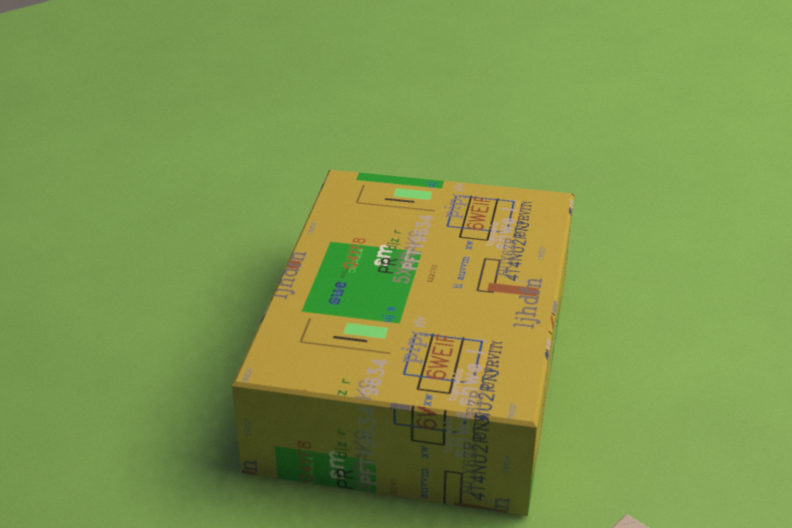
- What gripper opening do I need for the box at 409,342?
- 2.7 inches.
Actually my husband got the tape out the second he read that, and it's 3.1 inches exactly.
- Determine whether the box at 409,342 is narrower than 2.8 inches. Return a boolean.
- False
